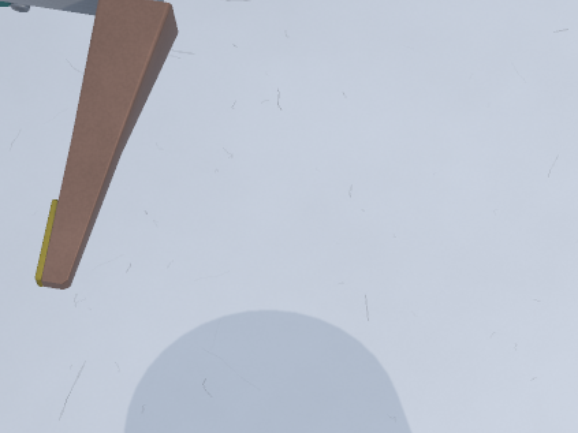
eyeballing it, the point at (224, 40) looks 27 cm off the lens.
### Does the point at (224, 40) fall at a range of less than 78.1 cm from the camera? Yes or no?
No.

